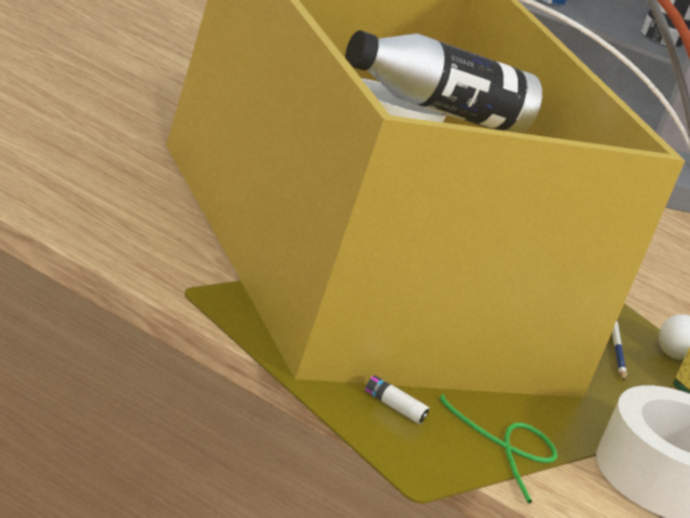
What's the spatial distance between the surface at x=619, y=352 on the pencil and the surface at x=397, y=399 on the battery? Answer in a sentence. Measured in 3D, the distance from the surface at x=619, y=352 on the pencil to the surface at x=397, y=399 on the battery is 0.28 metres.
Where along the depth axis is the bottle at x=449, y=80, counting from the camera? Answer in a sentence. The distance from the camera to the bottle at x=449, y=80 is 1.42 metres.
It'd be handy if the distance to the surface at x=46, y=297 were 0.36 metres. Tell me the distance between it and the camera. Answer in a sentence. In camera coordinates, the surface at x=46, y=297 has a depth of 2.79 metres.
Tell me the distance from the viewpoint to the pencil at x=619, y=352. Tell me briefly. The camera depth at the pencil at x=619, y=352 is 1.52 metres.
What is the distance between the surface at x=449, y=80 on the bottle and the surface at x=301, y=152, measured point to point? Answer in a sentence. From the surface at x=449, y=80 on the bottle to the surface at x=301, y=152 it is 0.15 metres.
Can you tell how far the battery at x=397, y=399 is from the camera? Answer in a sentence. Seen from the camera, the battery at x=397, y=399 lies at a depth of 1.32 metres.
